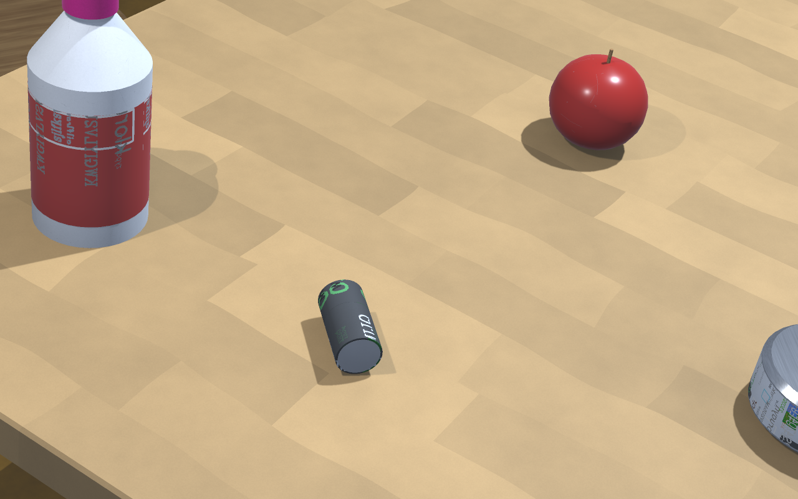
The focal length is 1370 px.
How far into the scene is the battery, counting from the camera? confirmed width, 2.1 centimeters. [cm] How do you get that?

True size ≈ 2.1 cm (your figure)
Edge pixels: (327, 334), (371, 319)
Size in pixels = sqrt((371 - 327)^2 + (334 - 319)^2) = 46 px
Distance = focal length * true size / size in pixels = 1370 * 2.1 / 46 = 62.5 cm
